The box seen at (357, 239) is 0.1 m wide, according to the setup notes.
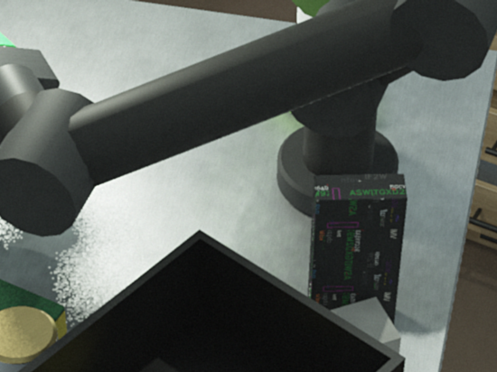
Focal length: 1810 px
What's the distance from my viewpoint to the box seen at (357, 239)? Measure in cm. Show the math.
Real size = 10.0 cm (given)
Endpoints: (310, 244), (401, 249)
Apparent size = sqrt((401 - 310)^2 + (249 - 244)^2) = 91 px
Distance = focal length * real size / apparent size = 1810 * 10.0 / 91 = 198.9 cm
